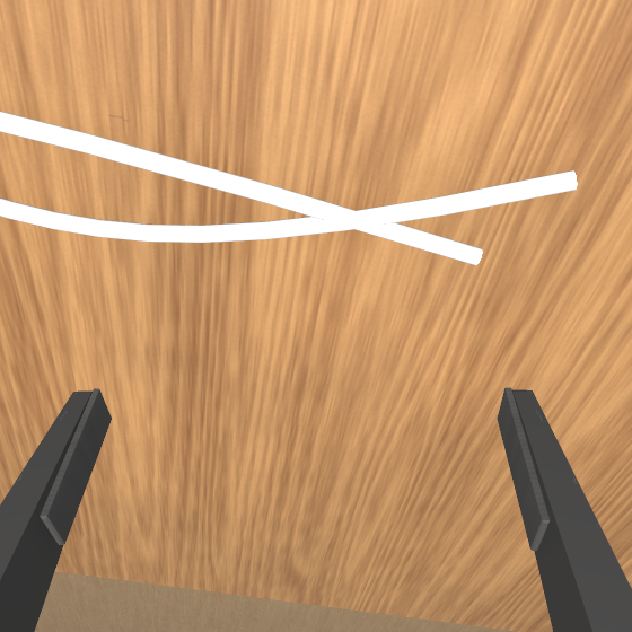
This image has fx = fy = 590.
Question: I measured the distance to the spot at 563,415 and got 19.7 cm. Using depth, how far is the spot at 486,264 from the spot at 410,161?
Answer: 3.8 cm

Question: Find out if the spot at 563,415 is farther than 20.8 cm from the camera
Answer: No

